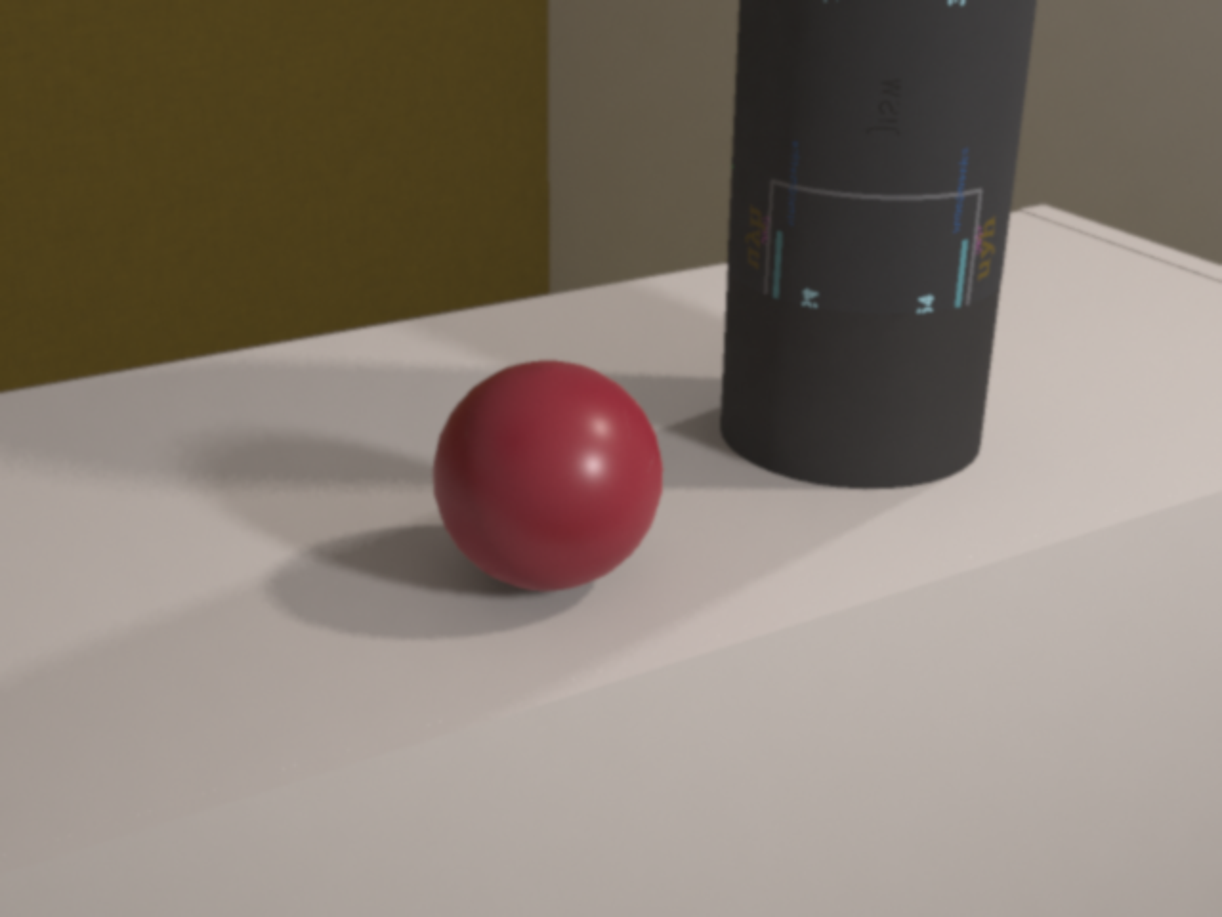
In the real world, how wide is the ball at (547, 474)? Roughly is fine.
I'd put it at 4 centimetres.
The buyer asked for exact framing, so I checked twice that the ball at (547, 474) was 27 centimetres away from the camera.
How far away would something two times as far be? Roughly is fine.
That comes to 54 centimetres.
